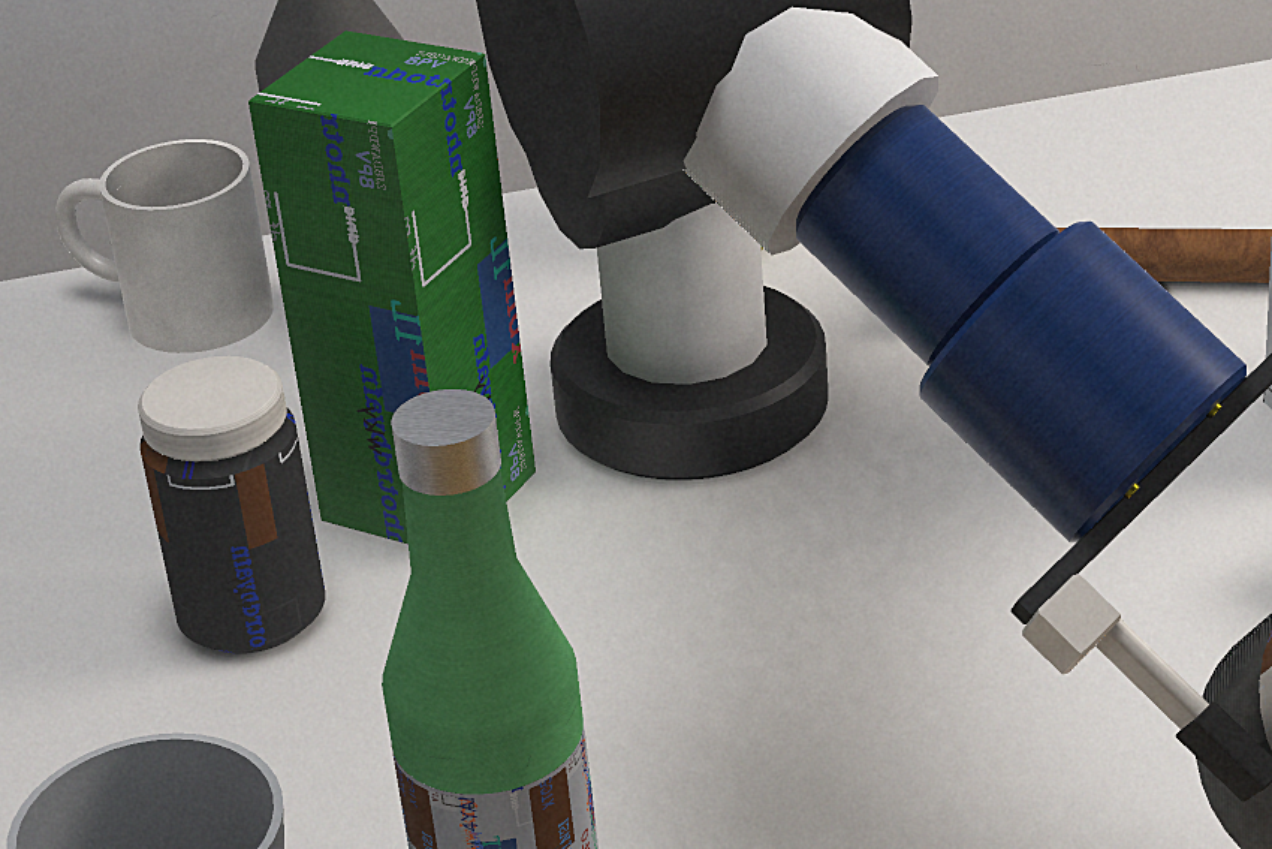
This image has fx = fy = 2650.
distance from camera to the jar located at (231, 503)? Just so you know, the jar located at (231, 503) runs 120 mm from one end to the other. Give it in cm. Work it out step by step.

Physical size = 12.0 cm (given)
Edge pixels: (202, 358), (260, 650)
Size in pixels = sqrt((260 - 202)**2 + (650 - 358)**2) = 298 px
Distance = focal length * physical size / size in pixels = 2650 * 12.0 / 298 = 106.7 cm
